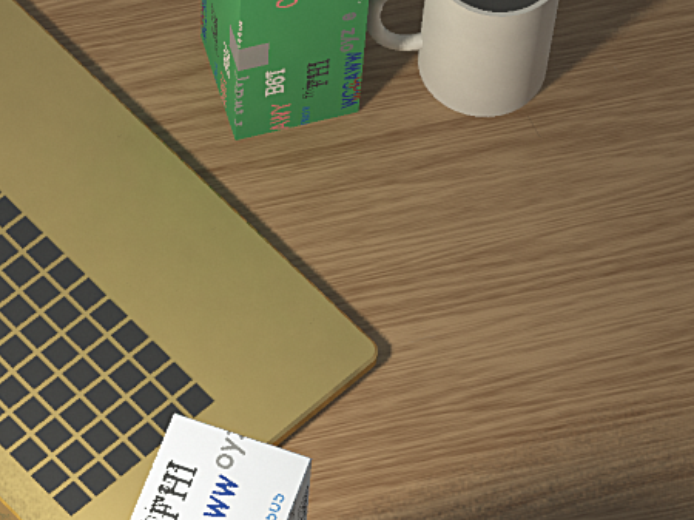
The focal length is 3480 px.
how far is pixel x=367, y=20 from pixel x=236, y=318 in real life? 0.2 m.
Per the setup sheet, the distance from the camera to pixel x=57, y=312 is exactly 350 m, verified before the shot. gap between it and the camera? It looks closer to 2.05 m, so I'd double-check that 350 m.
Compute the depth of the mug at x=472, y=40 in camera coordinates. 2.08 m.
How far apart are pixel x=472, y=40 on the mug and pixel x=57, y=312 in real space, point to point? 0.29 m.
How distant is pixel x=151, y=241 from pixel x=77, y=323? 0.07 m.
